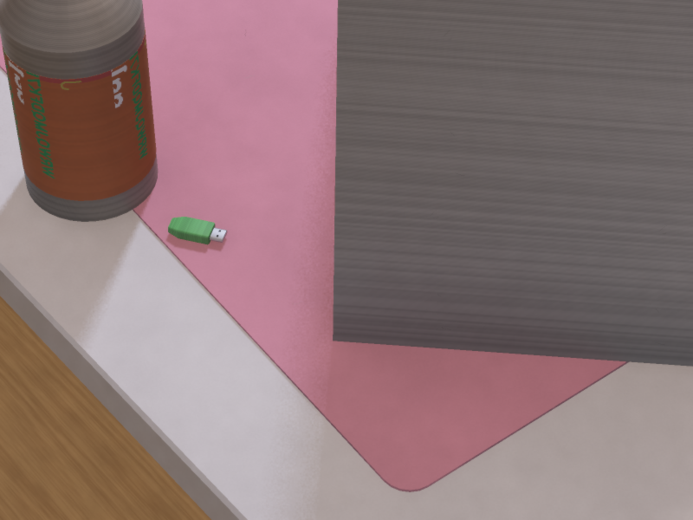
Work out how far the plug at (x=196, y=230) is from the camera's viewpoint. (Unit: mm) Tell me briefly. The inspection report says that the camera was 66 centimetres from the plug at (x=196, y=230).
Seen from the camera, the plug at (x=196, y=230) lies at a depth of 660 mm.
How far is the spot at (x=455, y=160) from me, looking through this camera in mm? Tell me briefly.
The spot at (x=455, y=160) has a depth from the camera of 556 mm.
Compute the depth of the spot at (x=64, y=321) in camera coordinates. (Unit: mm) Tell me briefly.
Relative to the camera, the spot at (x=64, y=321) sits at a depth of 634 mm.
